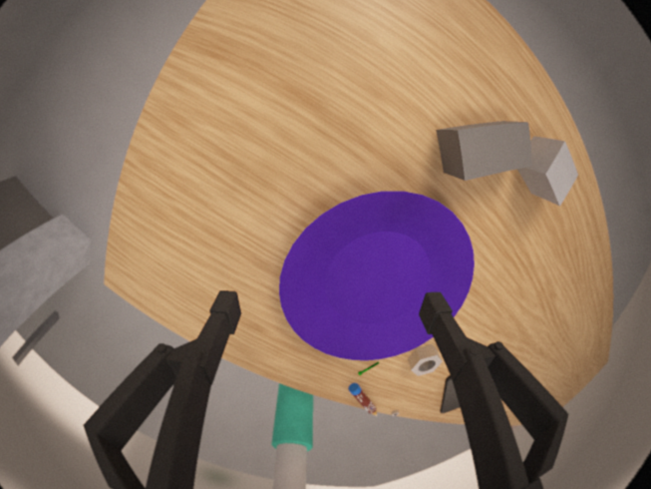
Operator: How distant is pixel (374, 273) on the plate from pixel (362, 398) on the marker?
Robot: roughly 21.2 cm
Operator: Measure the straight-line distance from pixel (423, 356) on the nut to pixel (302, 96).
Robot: roughly 30.9 cm
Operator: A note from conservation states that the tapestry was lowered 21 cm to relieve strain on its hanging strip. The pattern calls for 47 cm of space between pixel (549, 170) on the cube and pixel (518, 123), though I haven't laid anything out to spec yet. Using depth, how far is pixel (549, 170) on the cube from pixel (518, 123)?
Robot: roughly 5.3 cm
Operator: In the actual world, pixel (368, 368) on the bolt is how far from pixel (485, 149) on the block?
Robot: roughly 28.2 cm
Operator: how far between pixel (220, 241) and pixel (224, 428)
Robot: roughly 248 cm
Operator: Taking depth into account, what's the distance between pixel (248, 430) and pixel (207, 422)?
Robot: roughly 40.8 cm
